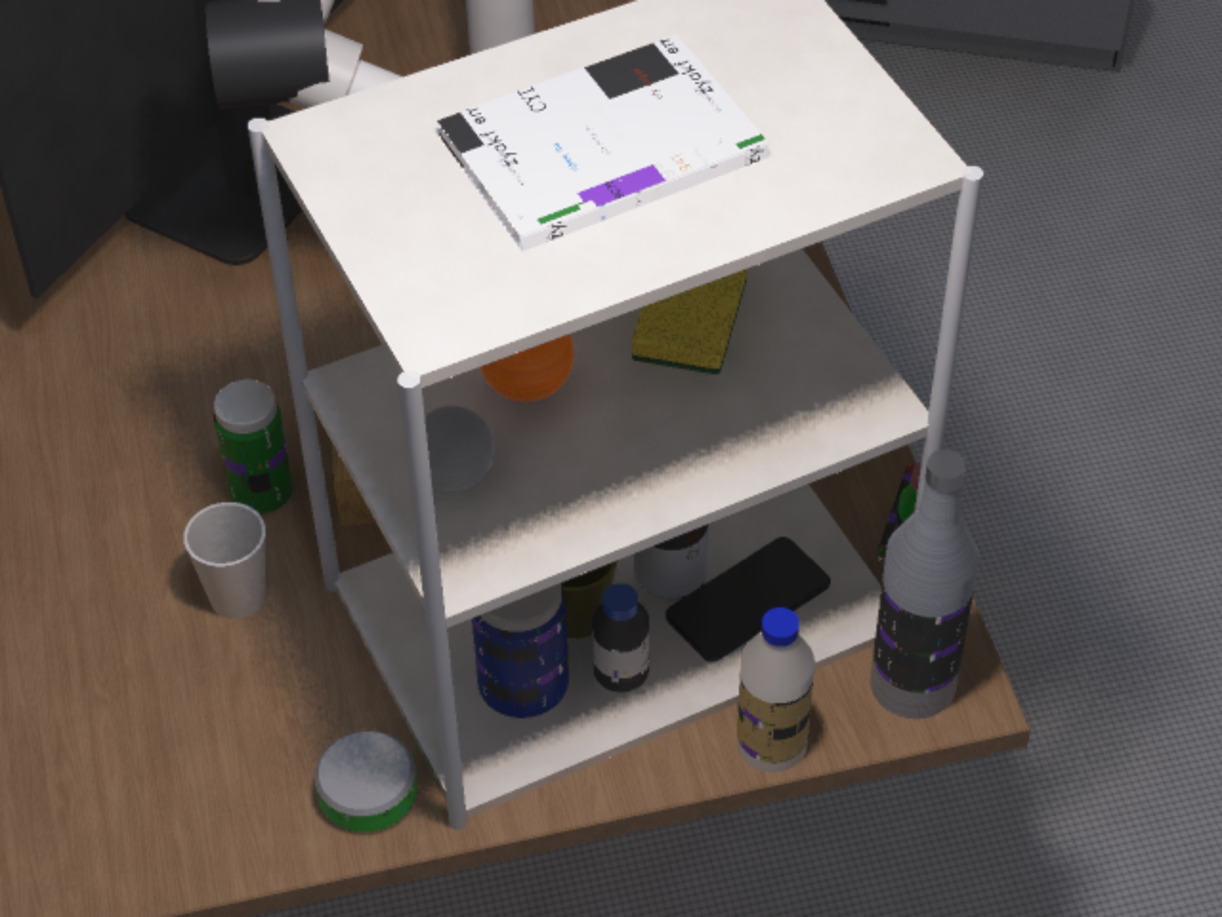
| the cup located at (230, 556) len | 0.3 feet |
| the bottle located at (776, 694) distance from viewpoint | 6.4 feet |
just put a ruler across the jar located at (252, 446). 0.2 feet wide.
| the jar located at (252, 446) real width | 0.2 feet |
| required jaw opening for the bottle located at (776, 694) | 0.2 feet |
